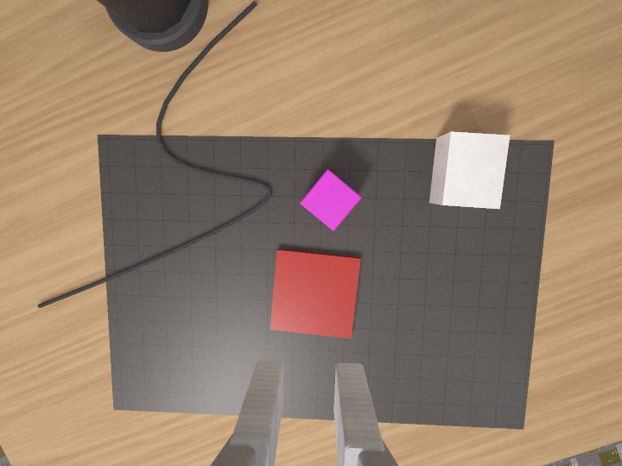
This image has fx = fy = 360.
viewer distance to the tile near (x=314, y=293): 356 mm
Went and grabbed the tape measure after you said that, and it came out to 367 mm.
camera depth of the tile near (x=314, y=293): 367 mm
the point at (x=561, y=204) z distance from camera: 351 mm
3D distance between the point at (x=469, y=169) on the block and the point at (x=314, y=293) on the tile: 186 mm
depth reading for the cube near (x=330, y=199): 321 mm
